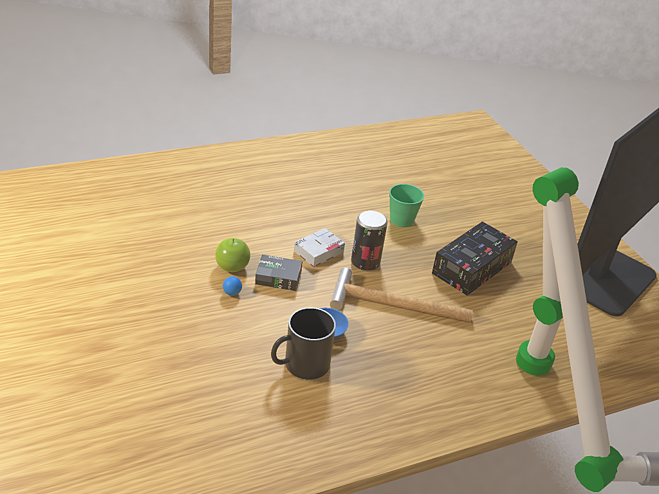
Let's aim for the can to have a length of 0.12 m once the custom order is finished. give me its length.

About 0.13 m.

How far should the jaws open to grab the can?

About 0.06 m.

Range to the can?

About 1.72 m.

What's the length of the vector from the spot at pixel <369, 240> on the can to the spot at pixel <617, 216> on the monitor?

About 0.51 m.

